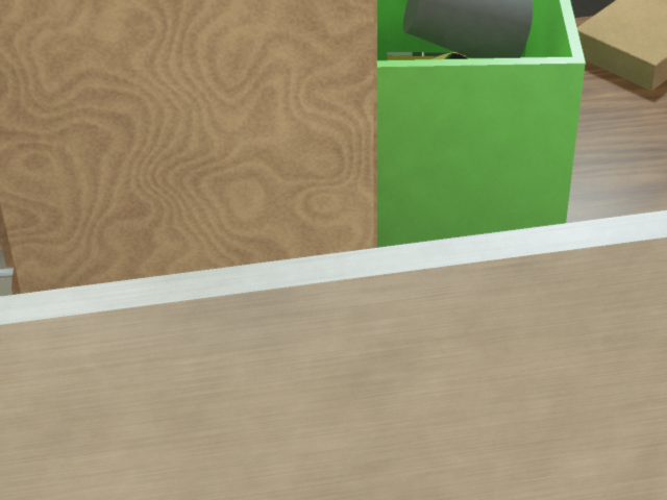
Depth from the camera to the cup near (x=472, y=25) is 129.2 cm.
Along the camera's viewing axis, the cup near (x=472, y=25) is 129.2 cm out.
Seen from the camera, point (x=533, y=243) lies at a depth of 68.8 cm.
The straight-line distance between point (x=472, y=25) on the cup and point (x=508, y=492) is 59.8 cm.
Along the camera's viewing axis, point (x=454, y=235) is 134 cm out.
